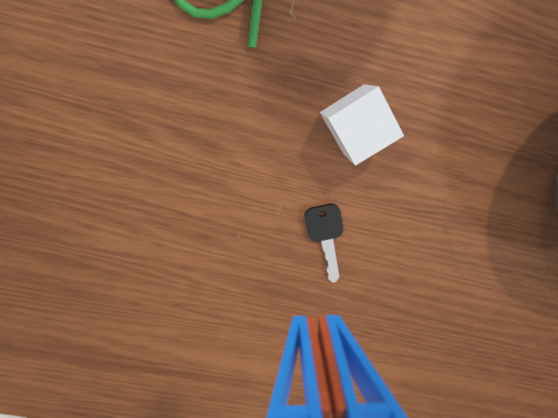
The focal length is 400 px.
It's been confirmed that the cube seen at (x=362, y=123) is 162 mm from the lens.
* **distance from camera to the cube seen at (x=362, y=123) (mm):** 162
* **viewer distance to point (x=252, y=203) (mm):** 195
